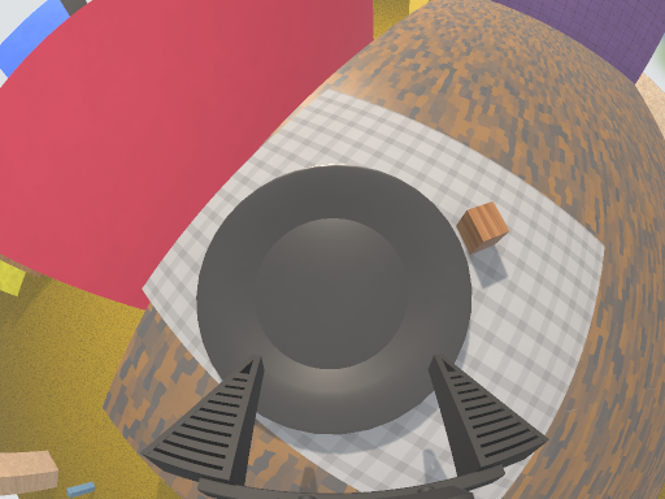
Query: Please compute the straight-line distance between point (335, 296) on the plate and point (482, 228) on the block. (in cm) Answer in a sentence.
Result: As the crow flies, point (335, 296) on the plate to point (482, 228) on the block is 13.2 centimetres.
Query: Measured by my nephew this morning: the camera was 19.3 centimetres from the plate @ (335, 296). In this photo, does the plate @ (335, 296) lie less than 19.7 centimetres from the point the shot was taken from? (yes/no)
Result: yes
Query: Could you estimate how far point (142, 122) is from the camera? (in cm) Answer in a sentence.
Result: The depth of point (142, 122) is 36.7 centimetres.
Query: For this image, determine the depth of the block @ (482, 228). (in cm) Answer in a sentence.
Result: The scene depth at the block @ (482, 228) is 17.5 centimetres.
